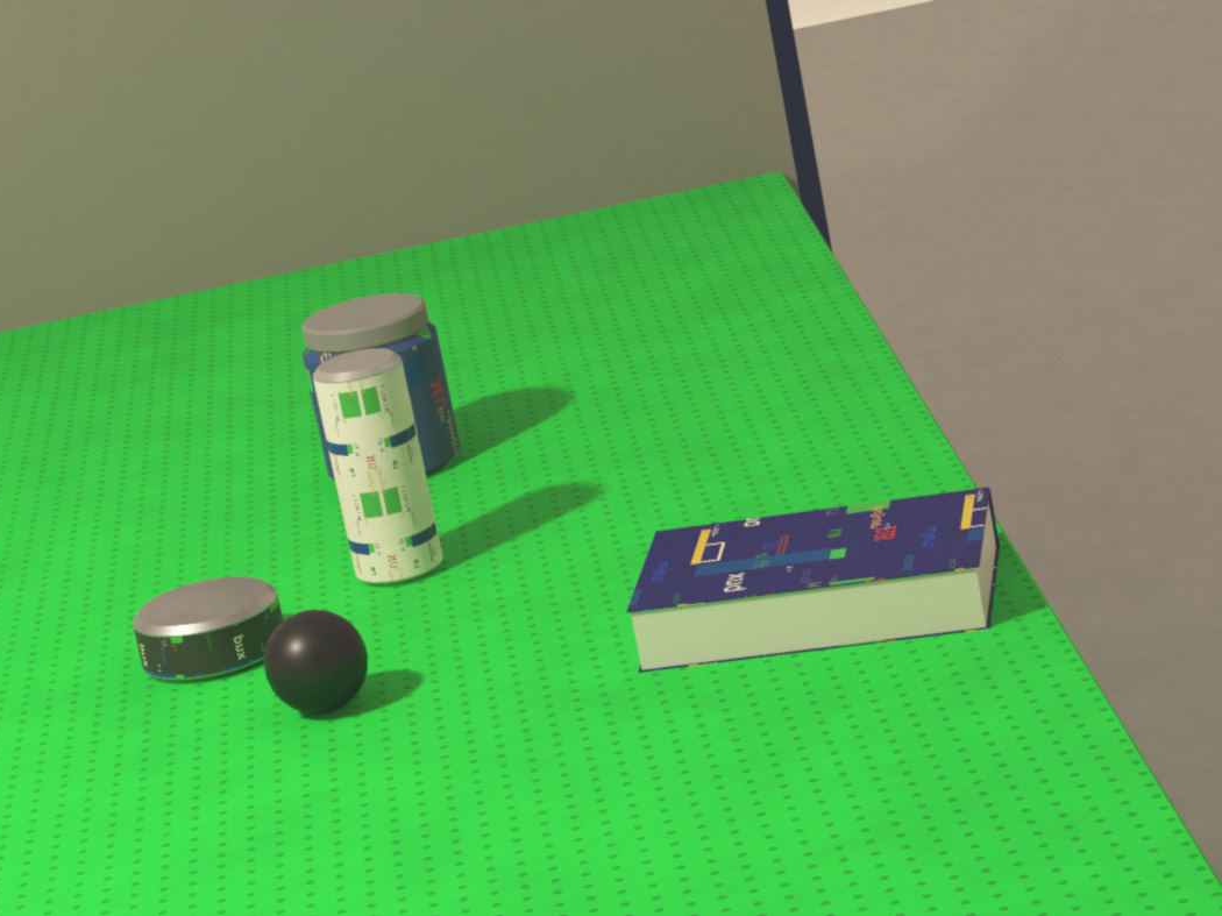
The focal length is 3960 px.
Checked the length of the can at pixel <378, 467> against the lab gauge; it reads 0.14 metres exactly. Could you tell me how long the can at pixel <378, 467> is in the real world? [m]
0.14

